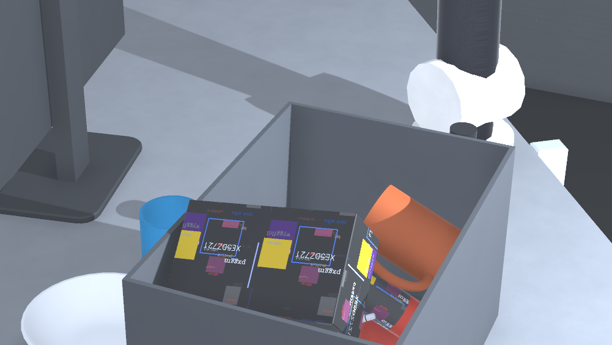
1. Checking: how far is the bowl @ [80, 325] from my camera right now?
Approx. 146.4 centimetres.
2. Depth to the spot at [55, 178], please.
Approx. 173.2 centimetres.
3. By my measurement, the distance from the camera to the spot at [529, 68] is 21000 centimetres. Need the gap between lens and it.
It looks closer to 381.9 centimetres, so I'd double-check that 21000 centimetres.
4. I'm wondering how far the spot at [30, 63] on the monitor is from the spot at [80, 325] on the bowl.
Approx. 34.1 centimetres.
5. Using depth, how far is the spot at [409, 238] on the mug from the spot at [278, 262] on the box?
Approx. 21.3 centimetres.
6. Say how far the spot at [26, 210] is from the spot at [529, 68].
Approx. 240.5 centimetres.
